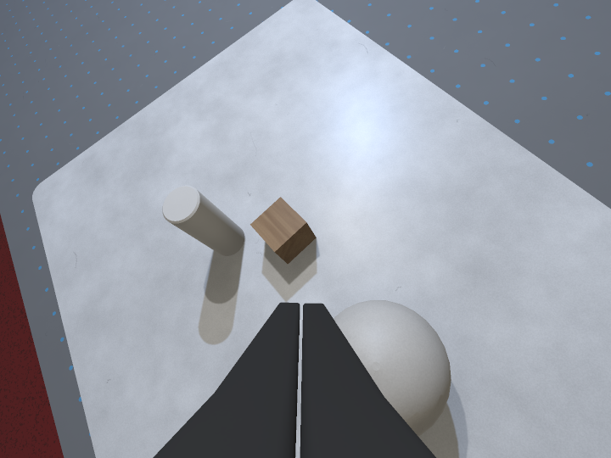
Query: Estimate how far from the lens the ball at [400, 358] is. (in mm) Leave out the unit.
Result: 139
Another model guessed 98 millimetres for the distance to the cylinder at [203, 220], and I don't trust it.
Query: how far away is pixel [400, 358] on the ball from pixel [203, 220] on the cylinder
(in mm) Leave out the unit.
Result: 137
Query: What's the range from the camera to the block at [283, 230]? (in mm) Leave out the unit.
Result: 218
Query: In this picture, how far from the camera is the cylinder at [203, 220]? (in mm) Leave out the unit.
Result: 205
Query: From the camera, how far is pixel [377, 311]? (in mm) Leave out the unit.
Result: 157
